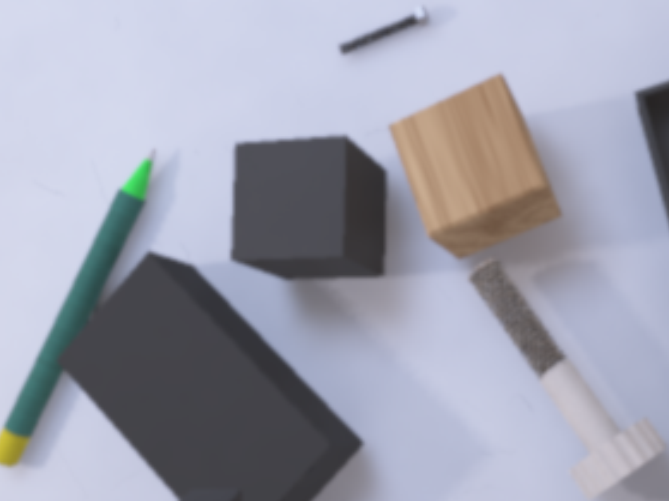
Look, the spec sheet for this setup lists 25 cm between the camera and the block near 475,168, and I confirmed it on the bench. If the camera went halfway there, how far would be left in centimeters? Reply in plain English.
Going by the figure you gave, it's 12.5 cm.
